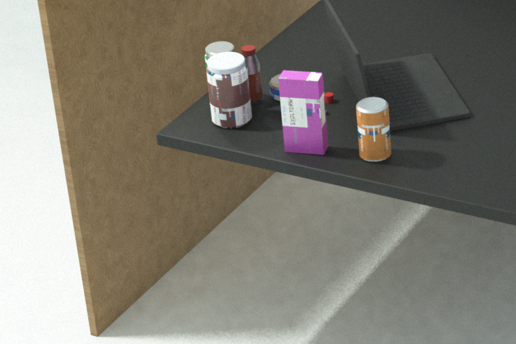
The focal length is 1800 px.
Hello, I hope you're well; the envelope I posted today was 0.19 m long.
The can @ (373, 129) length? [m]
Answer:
0.13 m
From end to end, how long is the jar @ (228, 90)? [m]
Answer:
0.16 m
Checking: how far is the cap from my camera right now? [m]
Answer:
3.95 m
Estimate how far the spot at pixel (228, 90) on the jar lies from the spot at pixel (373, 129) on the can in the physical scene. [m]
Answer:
0.35 m
